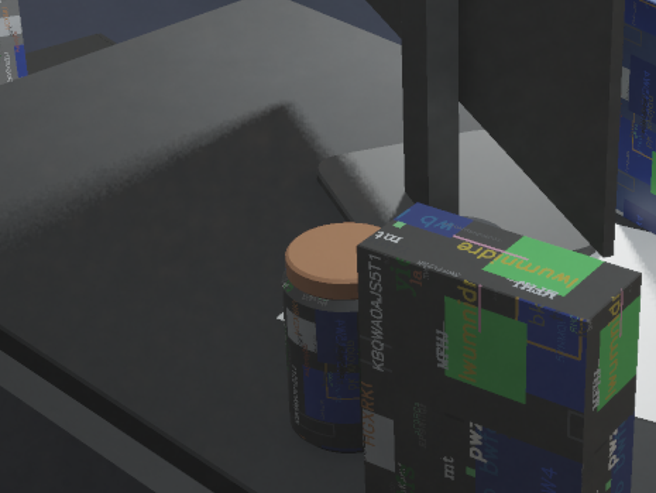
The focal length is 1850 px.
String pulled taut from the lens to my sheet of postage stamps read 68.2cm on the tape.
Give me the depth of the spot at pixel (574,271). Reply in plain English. Depth: 99.8cm.
